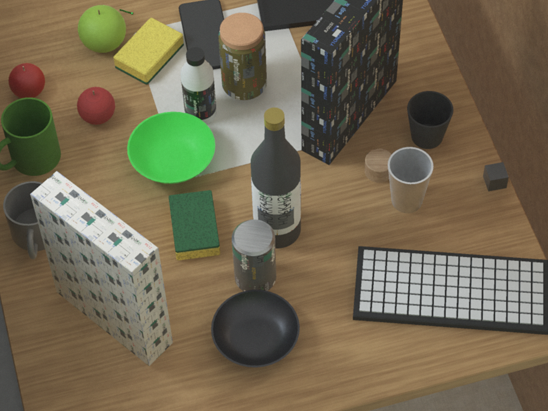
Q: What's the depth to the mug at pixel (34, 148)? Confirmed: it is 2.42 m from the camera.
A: 2.42 m
